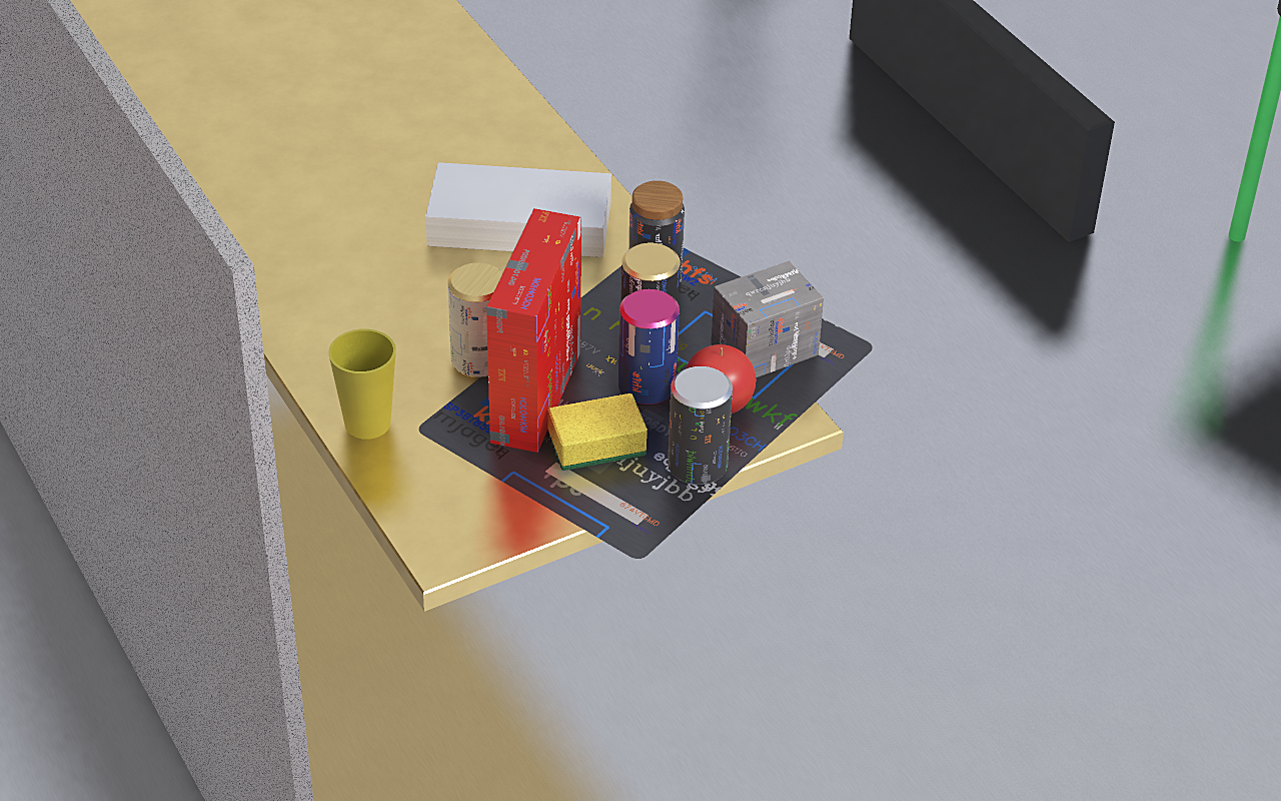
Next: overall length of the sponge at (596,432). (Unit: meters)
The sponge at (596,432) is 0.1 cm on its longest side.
0.1 cm can't be right. It looks like about 0.1m.
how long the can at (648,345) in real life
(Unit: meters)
0.13m.
